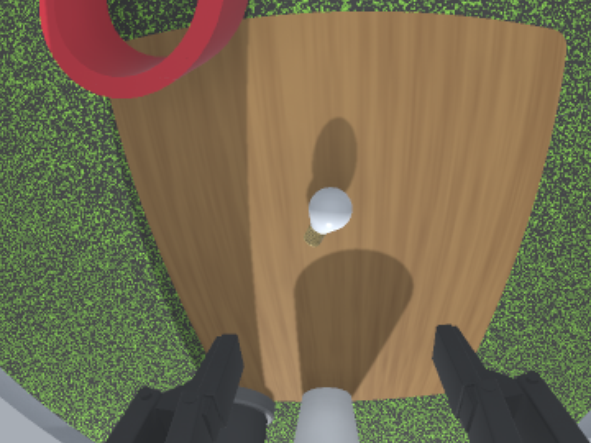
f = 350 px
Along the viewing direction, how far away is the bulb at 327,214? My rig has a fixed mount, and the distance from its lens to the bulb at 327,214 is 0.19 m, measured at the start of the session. 0.19 m
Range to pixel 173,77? 0.131 m
